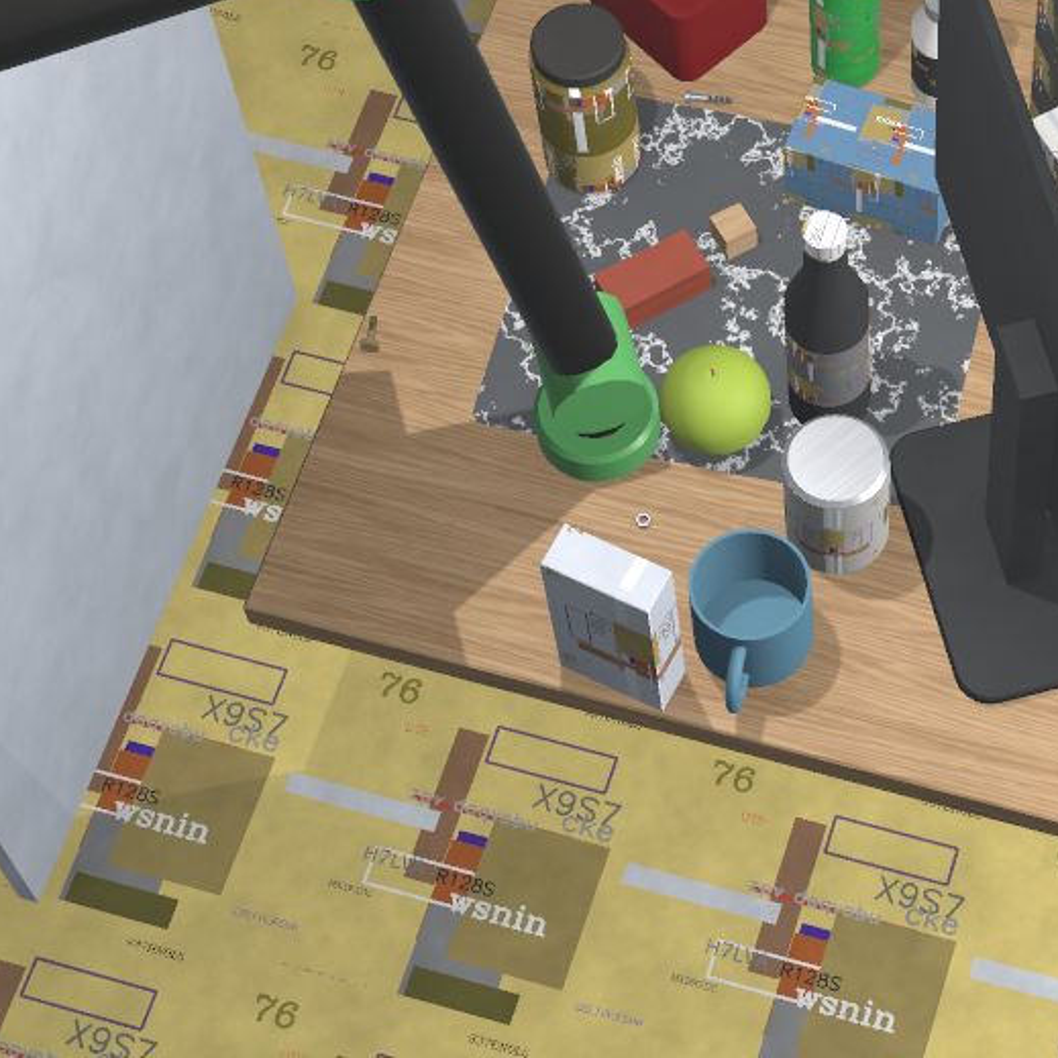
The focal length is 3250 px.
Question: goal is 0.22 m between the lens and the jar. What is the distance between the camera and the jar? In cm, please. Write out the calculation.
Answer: Actual size: about 7.0 cm
Opposite edges: (537, 105), (632, 90)
Apparent size = sqrt((632 - 537)^2 + (105 - 90)^2) = 96 px
Depth = focal length * actual size / apparent size = 3250 * 7.0 / 96 = 237.0 cm
